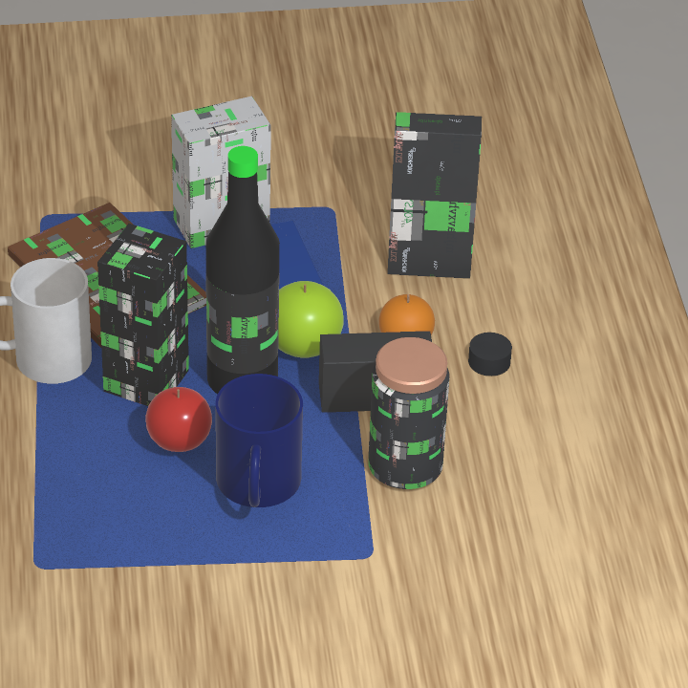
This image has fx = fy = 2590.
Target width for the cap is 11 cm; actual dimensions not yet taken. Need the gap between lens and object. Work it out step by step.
Physical size ~ 4.4 cm
Endpoints: (469, 352), (510, 356)
Size in pixels = sqrt((510 - 469)**2 + (356 - 352)**2) = 41 px
Depth = focal length * physical size / size in pixels = 2590 * 4.4 / 41 = 278.0 cm
